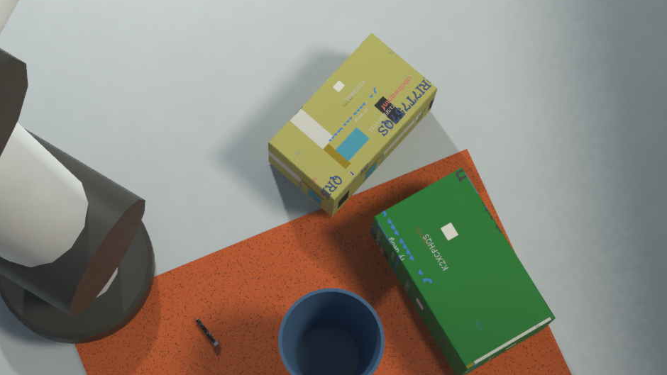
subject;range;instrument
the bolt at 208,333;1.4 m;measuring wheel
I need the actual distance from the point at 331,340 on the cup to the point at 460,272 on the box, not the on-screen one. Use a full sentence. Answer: Measured point to point, the point at 331,340 on the cup and the point at 460,272 on the box are 0.14 m apart.
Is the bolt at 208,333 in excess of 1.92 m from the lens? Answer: no
